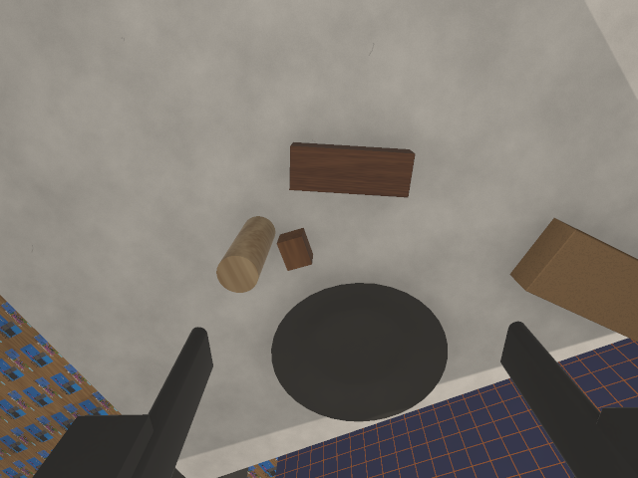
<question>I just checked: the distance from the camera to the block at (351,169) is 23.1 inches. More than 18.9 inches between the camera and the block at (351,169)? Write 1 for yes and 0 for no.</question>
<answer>1</answer>
